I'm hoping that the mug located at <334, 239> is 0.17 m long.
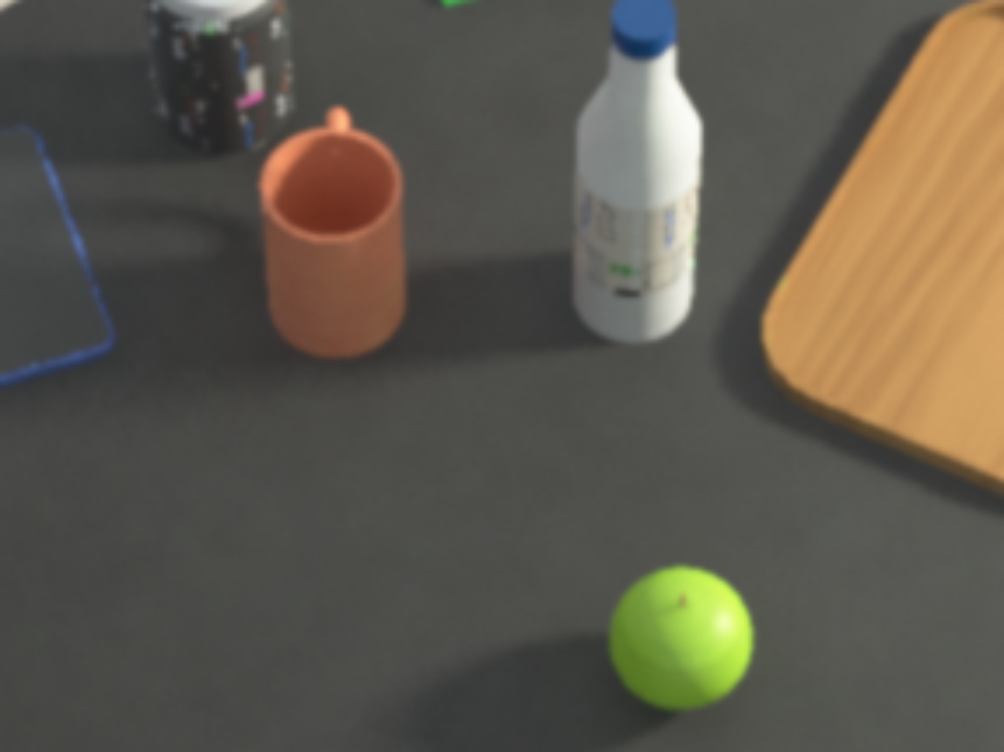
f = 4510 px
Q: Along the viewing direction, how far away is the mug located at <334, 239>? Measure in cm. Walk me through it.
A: Physical size ≈ 12.3 cm
Edge pixels: (329, 113), (337, 355)
Apparent size = √((337 - 329)² + (355 - 113)²) = 242 px
Distance from the camera = focal length · physical size / apparent size = 4510 · 12.3 / 242 = 229.2 cm
